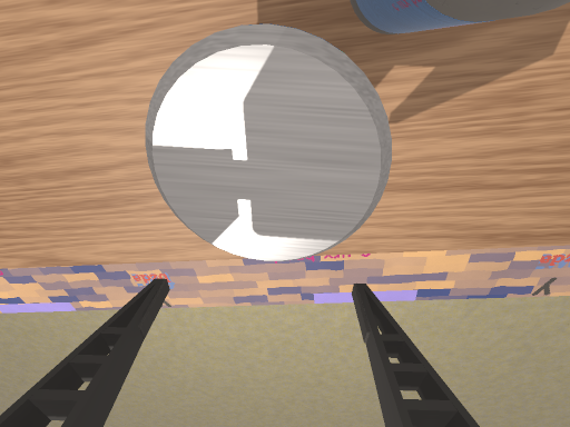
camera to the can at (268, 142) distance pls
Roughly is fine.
Maybe 7 cm.
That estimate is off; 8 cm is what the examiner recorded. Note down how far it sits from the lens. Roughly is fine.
Depth: 8 cm.
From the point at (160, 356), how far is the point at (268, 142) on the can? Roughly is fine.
Straight line: 289 cm.
